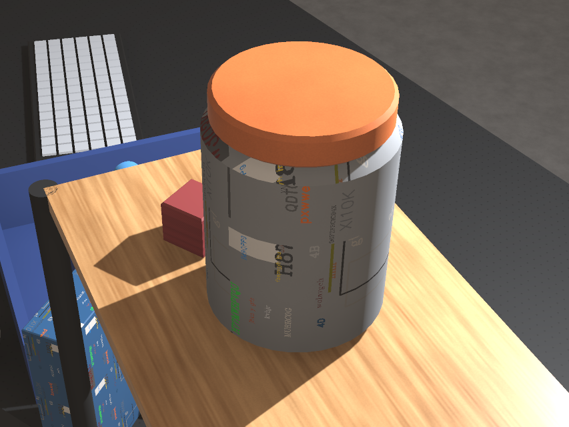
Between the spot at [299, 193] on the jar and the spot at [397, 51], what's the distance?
About 2692 mm
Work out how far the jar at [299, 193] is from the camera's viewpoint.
About 371 mm
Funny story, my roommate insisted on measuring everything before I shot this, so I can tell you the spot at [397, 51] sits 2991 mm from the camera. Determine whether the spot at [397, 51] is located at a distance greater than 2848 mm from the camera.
Yep
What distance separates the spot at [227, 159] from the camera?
About 380 mm
